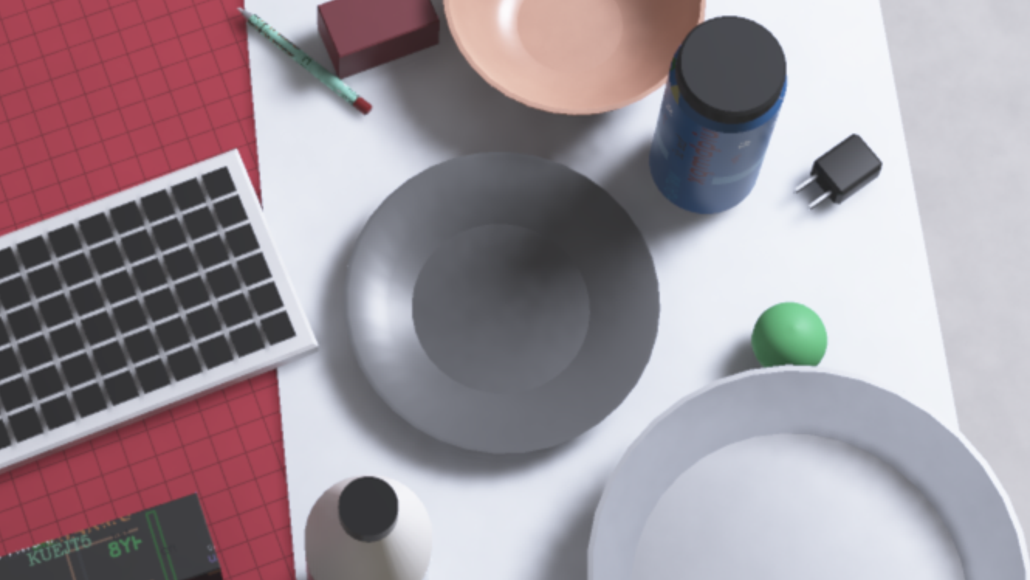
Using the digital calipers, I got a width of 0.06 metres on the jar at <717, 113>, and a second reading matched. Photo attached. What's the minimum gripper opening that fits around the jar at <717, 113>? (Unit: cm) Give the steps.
Real size = 6.0 cm (your figure)
So the width is 6.0 cm.
